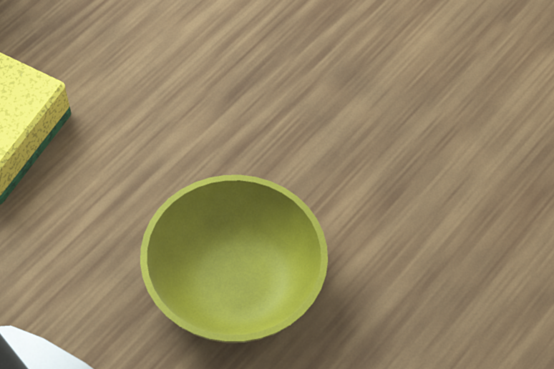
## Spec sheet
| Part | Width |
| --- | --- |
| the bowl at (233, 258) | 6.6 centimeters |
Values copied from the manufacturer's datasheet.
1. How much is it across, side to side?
6.6 centimeters
